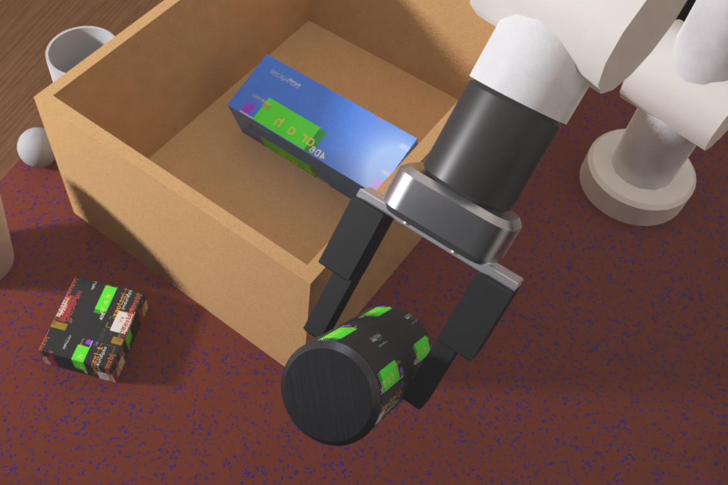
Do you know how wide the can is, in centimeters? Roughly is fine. approx. 6 centimeters
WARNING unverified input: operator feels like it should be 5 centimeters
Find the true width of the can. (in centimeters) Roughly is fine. approx. 6 centimeters
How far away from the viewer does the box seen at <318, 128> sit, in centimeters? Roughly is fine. approx. 79 centimeters
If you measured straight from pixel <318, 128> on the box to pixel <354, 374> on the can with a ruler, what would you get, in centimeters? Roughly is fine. approx. 37 centimeters
